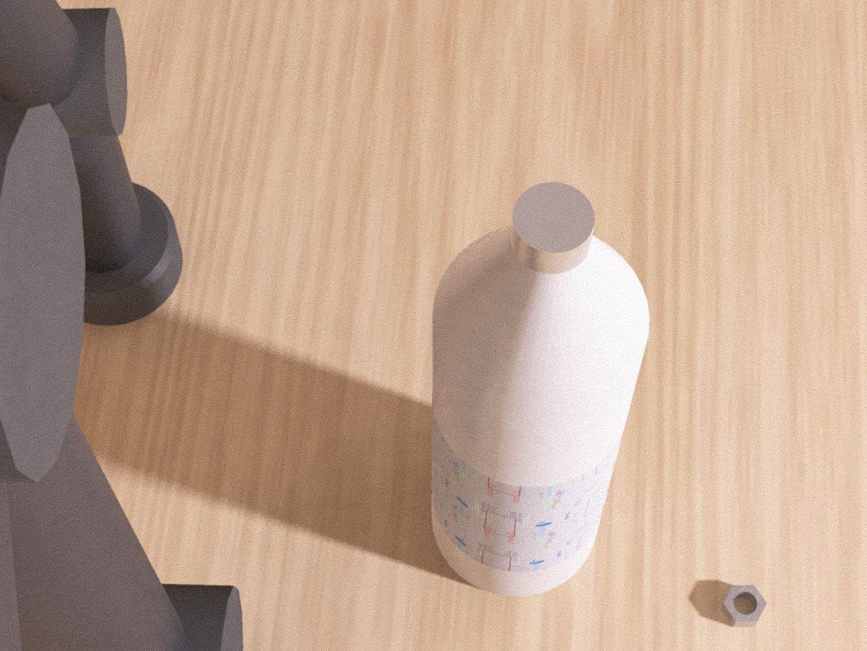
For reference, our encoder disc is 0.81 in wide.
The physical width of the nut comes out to 0.8 in.
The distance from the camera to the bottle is 25.6 in.
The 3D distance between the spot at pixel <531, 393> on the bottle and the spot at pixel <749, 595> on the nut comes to 10.5 in.
